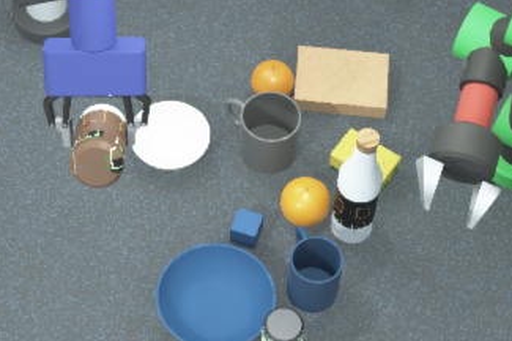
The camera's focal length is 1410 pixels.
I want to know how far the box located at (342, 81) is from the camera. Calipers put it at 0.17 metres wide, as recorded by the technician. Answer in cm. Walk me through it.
Actual size = 17.0 cm (given)
Edges: (297, 77), (386, 86)
Apparent size = sqrt((386 - 297)^2 + (86 - 77)^2) = 89 px
Depth = focal length * actual size / apparent size = 1410 * 17.0 / 89 = 269.3 cm
